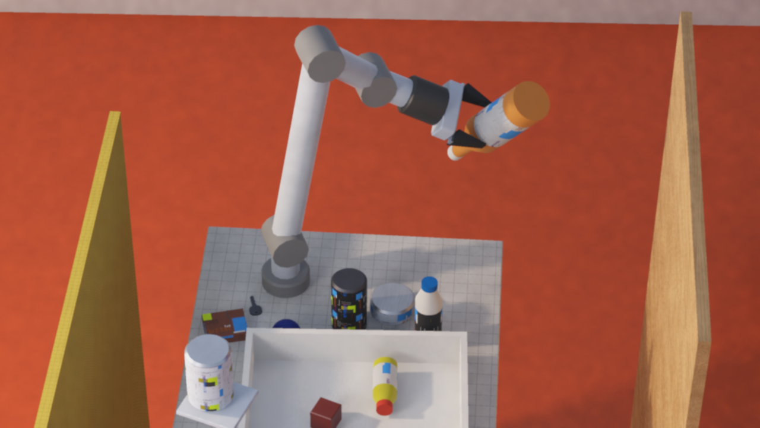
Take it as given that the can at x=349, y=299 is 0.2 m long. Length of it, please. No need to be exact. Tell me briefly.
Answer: 0.2 m.
